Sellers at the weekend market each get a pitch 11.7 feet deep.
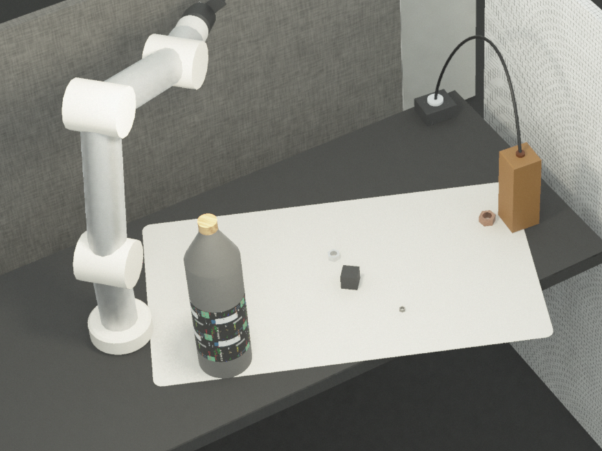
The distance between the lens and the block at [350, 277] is 10.1 feet.
